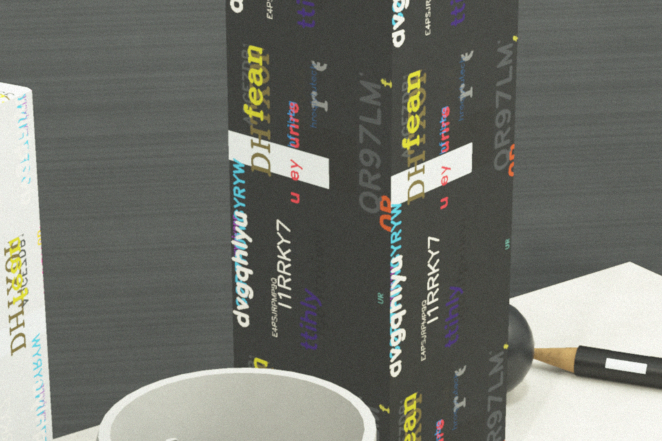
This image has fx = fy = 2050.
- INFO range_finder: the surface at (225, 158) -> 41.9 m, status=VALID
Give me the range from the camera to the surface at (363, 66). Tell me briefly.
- Estimated at 25.3 in.
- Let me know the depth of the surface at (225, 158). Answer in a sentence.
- That 41.9 m doesn't fit this picture. I'd estimate 41.9 in.
